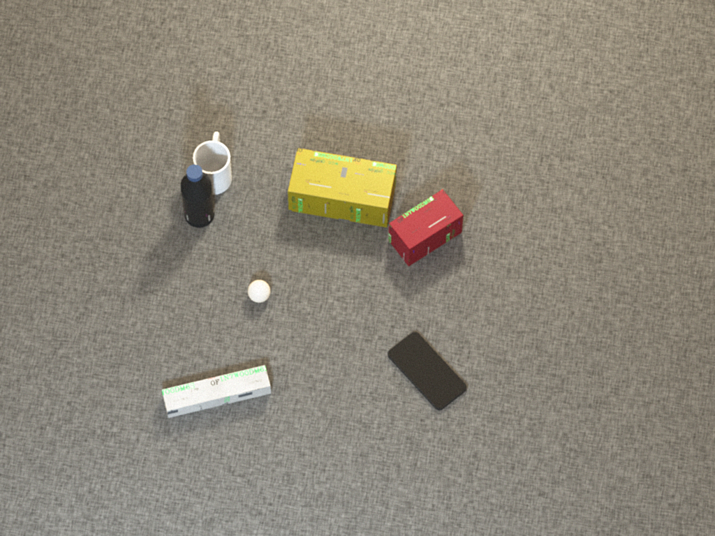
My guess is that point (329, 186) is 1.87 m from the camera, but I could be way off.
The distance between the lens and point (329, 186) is 5.1 m.
